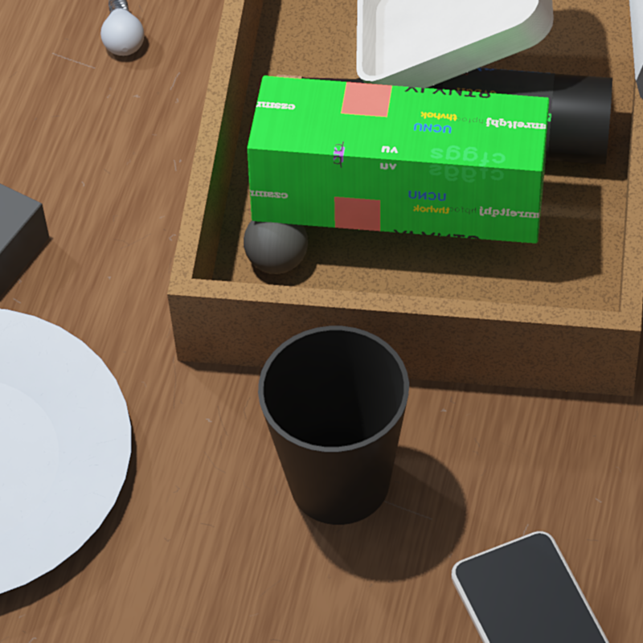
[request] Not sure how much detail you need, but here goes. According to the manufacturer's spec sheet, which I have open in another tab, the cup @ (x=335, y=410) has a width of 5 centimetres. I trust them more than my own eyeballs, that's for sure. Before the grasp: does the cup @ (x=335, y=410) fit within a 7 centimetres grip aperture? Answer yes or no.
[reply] Yes.
